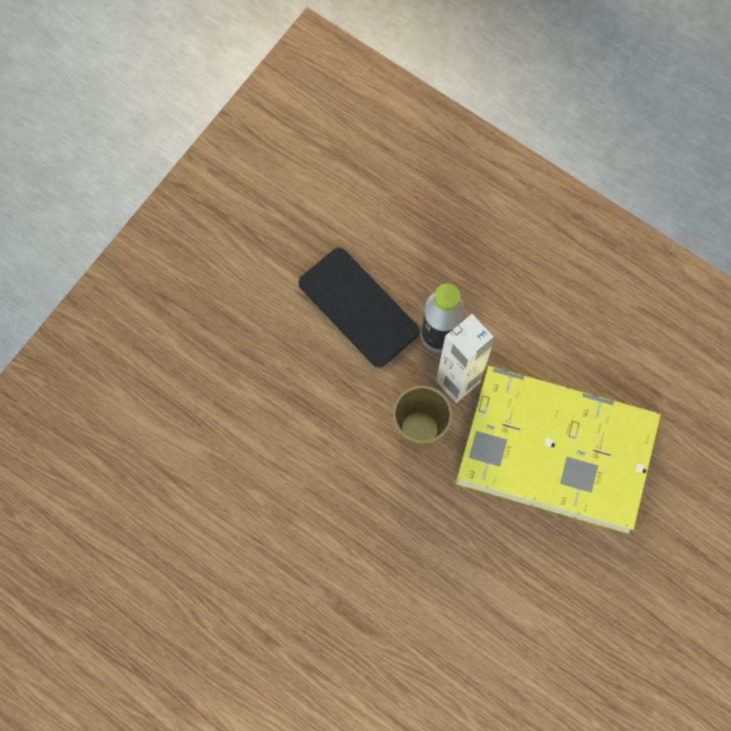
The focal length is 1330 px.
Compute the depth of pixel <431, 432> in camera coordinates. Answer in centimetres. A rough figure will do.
166 cm.
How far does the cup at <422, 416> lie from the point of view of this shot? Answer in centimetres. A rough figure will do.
167 cm.
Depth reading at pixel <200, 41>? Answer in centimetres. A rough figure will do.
279 cm.
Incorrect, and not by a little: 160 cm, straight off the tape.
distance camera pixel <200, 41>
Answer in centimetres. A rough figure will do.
160 cm.
